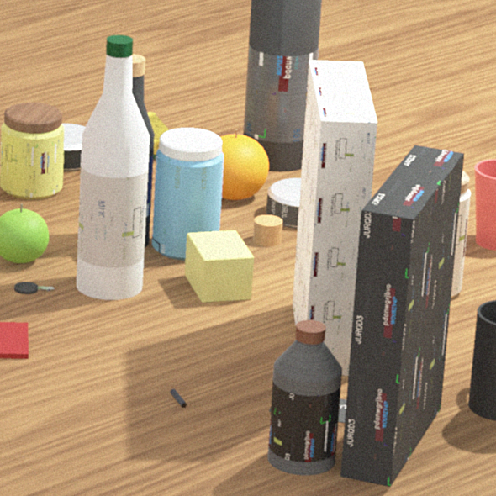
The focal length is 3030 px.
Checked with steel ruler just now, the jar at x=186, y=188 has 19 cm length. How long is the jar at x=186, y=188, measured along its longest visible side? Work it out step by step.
Physical size ≈ 19.0 cm, as given
No estimate is needed, so the answer is 19.0 cm.
